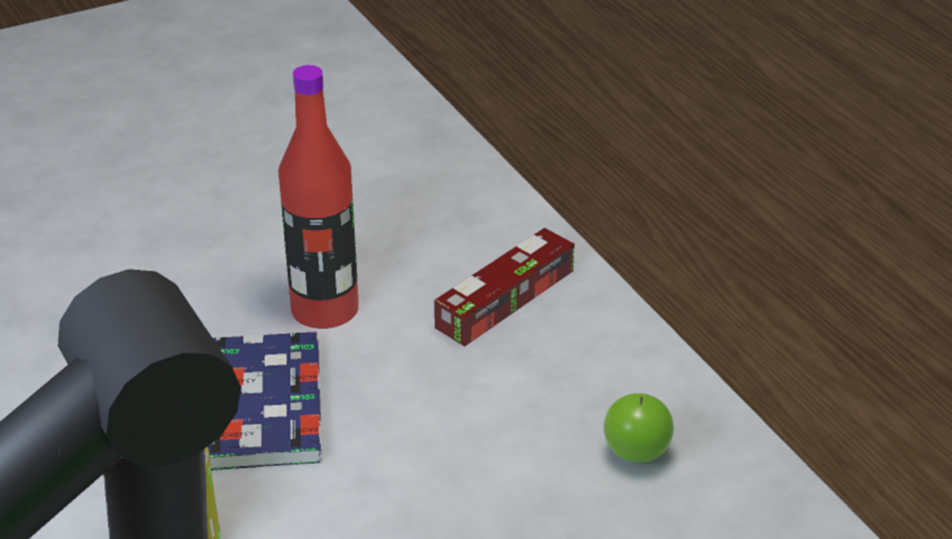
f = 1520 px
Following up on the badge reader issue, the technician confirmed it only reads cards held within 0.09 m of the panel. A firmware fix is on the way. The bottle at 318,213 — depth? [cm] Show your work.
Actual size ≈ 7.3 cm
Endpoints: (281, 199), (351, 194)
Apparent size = √((351 - 281)² + (199 - 194)²) = 70 px
Distance = focal length × actual size / apparent size = 1520 × 7.3 / 70 = 158.5 cm
